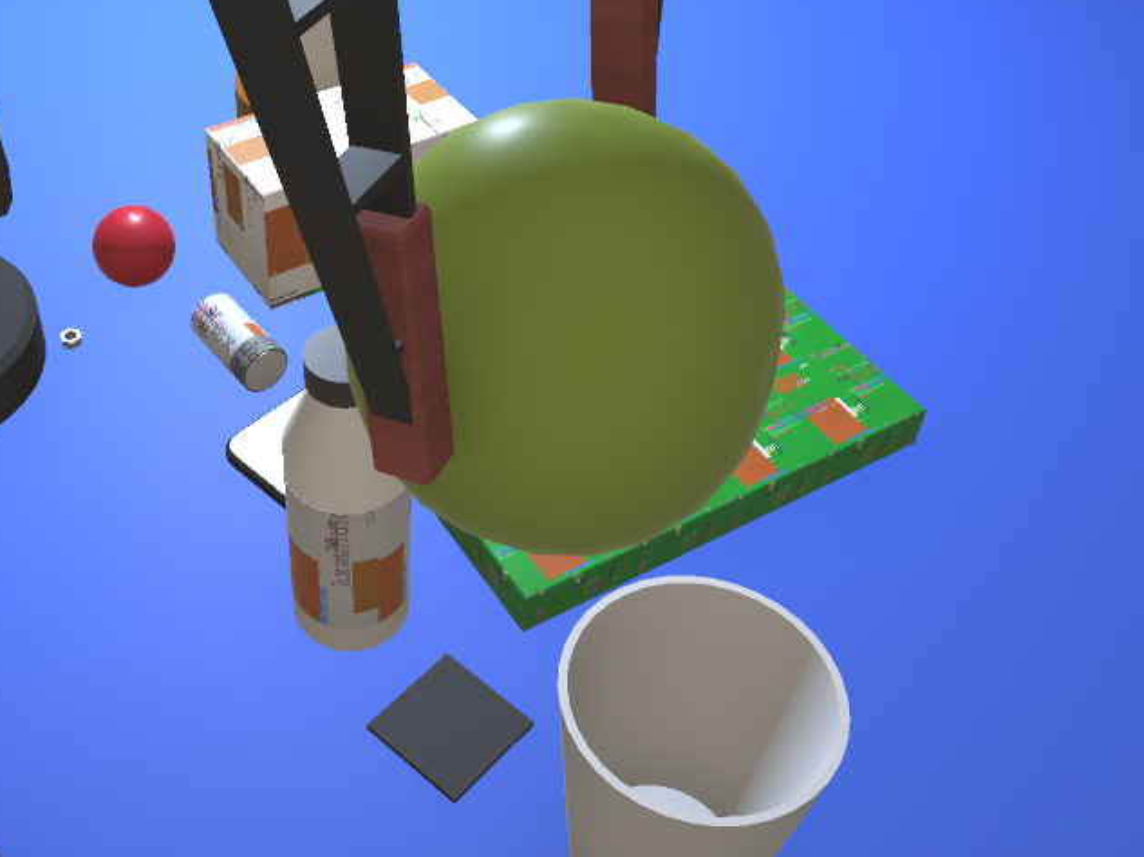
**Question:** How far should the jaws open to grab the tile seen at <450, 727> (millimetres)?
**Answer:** 46 millimetres.

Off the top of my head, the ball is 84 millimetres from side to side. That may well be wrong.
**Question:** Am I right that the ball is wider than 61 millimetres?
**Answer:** Nope.

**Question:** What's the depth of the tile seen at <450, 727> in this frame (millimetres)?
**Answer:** 570 millimetres.

